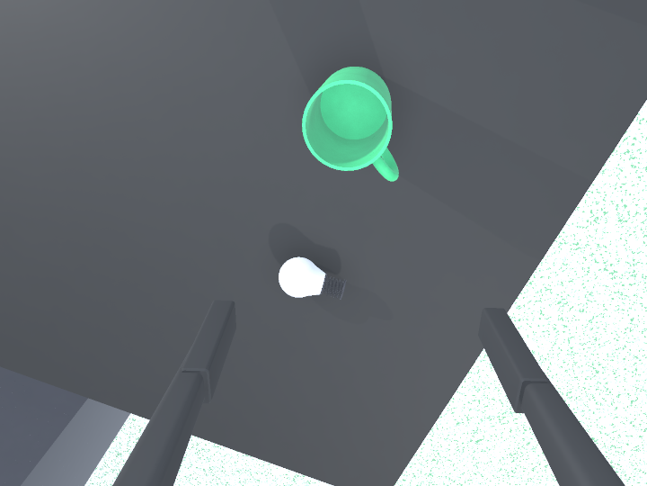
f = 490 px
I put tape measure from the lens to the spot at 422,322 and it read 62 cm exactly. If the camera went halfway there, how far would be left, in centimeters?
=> That comes to 31 cm.
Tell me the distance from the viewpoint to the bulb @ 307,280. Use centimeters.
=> Depth: 56.4 cm.
